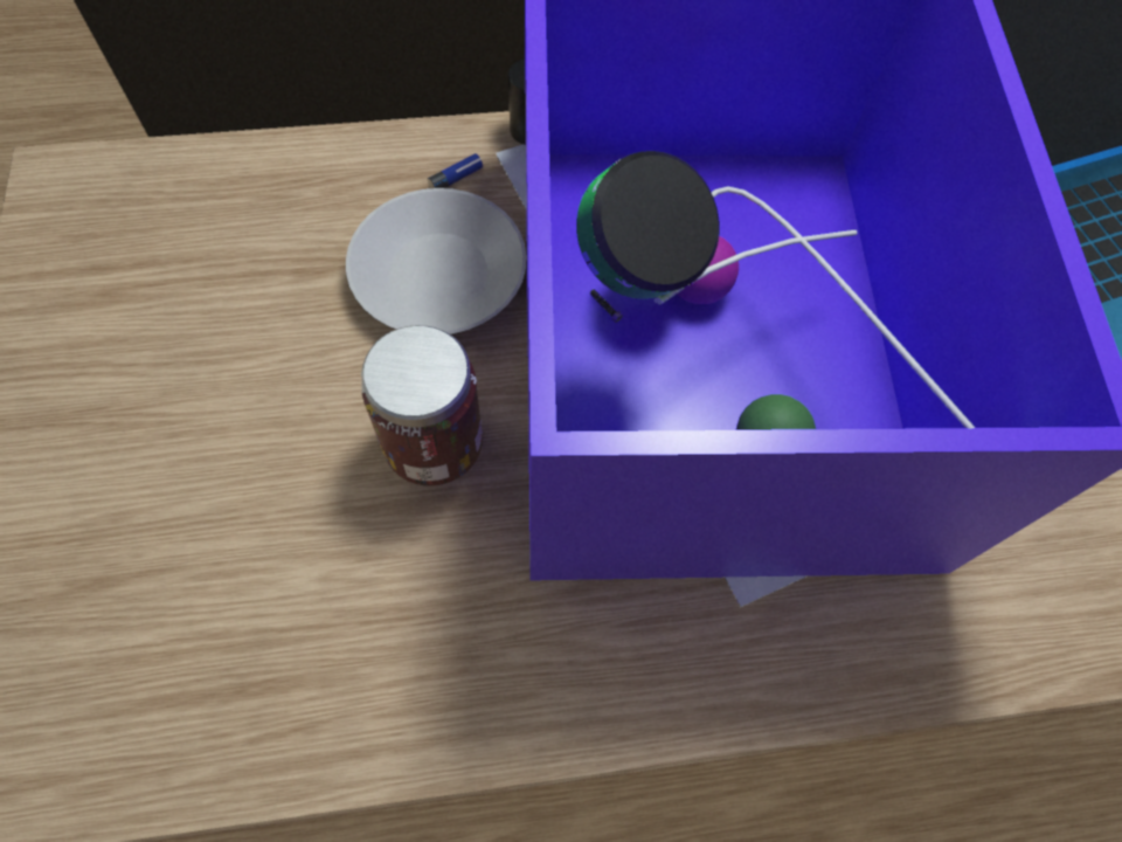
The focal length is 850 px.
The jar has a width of 7 centimetres.
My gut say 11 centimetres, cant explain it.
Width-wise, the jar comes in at 7 centimetres.
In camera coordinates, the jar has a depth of 52.7 centimetres.
